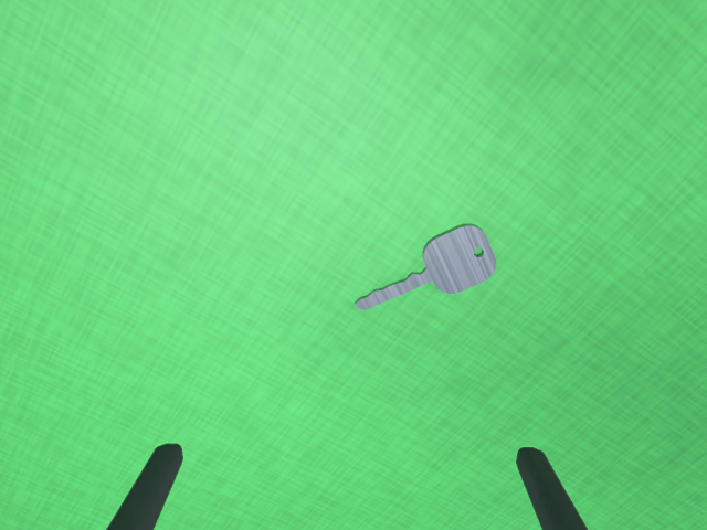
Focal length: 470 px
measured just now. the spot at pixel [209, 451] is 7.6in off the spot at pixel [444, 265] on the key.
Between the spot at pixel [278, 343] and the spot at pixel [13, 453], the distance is 7.6in.
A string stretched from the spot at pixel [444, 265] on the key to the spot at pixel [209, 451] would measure 7.6in.
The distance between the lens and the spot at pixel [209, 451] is 11.9in.
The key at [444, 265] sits 9.7in from the camera.
